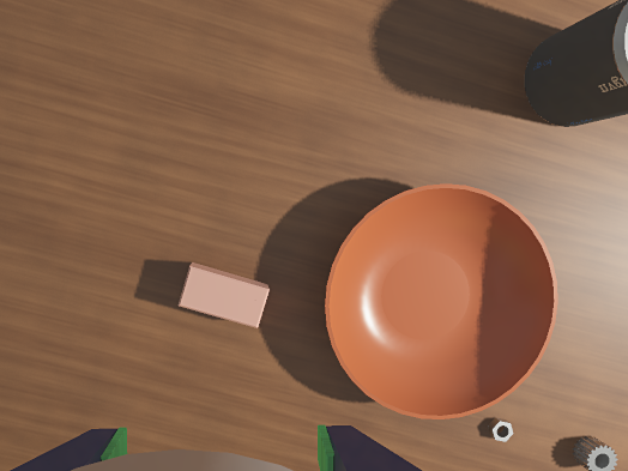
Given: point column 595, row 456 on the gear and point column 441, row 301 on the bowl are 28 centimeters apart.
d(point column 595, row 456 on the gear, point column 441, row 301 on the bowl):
28 centimeters.
